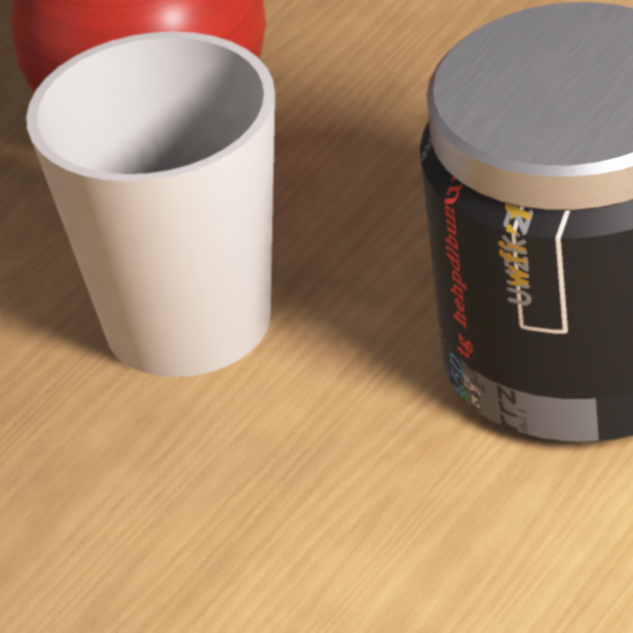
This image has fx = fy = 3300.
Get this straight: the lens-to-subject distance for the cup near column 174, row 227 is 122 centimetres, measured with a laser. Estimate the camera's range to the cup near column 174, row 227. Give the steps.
Distance: about 122.0 cm, as given
Answer: 122.0 cm
